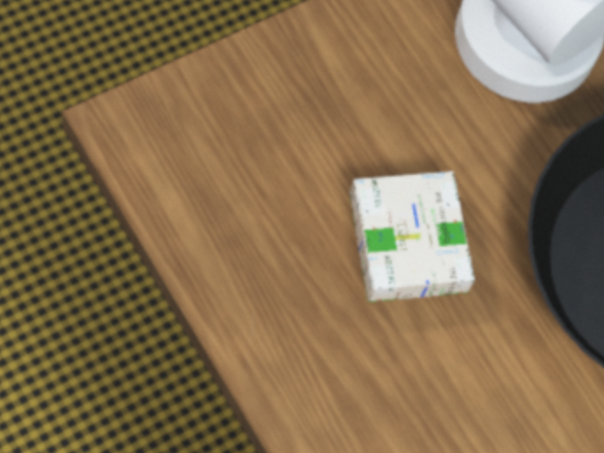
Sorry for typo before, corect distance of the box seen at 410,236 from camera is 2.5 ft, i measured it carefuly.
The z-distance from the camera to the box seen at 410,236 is 2.5 ft.
